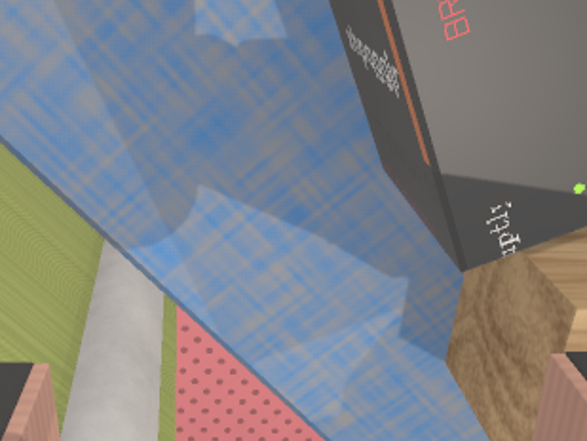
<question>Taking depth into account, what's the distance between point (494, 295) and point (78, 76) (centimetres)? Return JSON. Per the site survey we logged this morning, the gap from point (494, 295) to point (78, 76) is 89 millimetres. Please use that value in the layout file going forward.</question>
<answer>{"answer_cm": 8.9}</answer>
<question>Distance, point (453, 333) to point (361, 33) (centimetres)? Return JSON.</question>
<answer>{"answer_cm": 7.9}</answer>
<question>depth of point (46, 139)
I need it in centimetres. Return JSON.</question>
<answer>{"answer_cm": 12.6}</answer>
